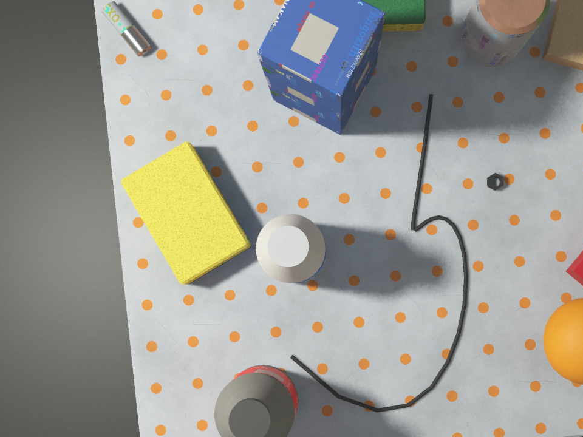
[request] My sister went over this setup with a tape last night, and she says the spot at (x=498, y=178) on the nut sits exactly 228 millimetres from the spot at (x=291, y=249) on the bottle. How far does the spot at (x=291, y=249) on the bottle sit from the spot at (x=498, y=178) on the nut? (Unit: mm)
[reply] 228 mm.
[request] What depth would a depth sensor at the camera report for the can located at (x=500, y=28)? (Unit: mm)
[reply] 847 mm.
